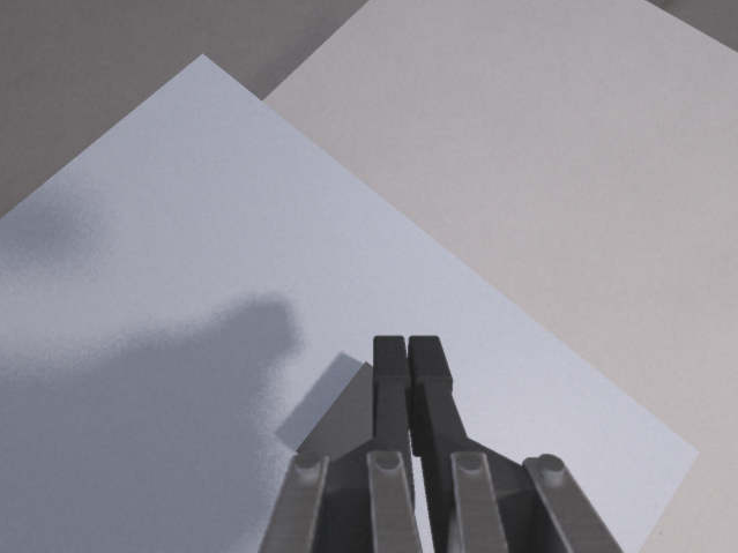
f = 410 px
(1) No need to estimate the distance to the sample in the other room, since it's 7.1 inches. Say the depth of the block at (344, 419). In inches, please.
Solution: ~8.4 inches.
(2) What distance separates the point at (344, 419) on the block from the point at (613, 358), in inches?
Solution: ~6.8 inches.
